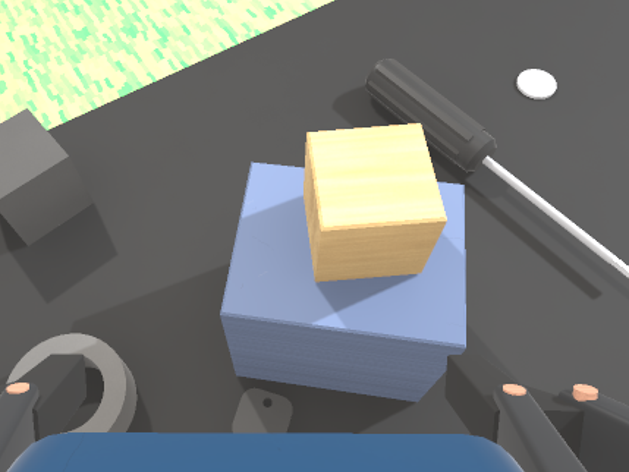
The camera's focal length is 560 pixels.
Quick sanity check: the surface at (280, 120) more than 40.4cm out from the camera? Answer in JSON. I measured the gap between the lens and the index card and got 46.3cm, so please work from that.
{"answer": false}

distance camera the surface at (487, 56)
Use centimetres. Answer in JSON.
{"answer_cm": 34.5}

